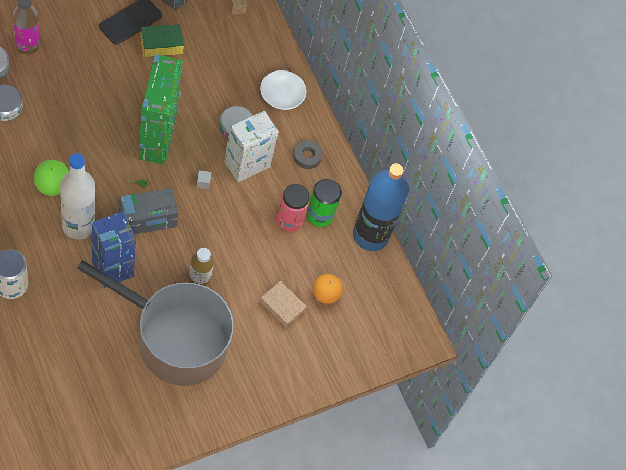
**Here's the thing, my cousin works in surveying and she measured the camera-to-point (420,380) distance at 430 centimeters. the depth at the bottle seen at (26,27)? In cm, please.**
375 centimeters.

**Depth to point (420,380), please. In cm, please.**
430 centimeters.

